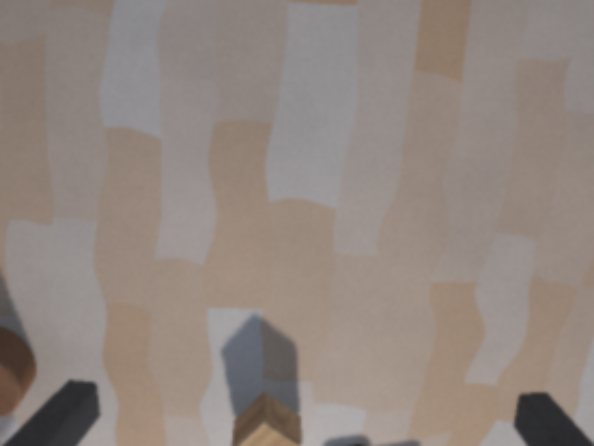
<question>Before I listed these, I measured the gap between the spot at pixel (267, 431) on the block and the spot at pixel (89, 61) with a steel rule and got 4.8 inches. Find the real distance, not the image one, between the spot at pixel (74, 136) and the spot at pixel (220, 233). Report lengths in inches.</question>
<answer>2</answer>
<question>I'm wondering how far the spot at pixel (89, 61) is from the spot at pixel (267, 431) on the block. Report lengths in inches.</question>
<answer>4.8</answer>
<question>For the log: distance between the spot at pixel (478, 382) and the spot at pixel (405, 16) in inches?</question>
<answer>4.8</answer>
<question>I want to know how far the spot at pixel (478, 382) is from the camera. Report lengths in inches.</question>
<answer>7.1</answer>
